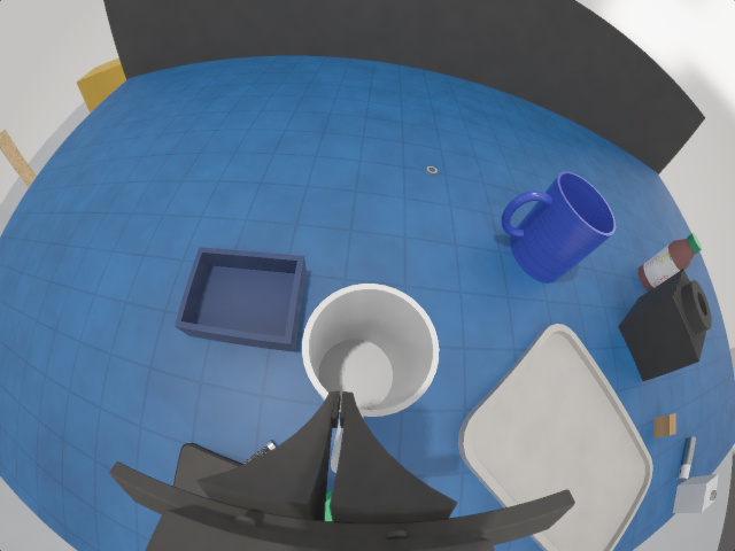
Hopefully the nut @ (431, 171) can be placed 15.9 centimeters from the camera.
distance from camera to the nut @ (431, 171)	33.3 centimeters
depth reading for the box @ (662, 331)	20.5 centimeters
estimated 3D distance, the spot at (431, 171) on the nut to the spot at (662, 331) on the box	35.9 centimeters
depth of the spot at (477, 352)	23.8 centimeters
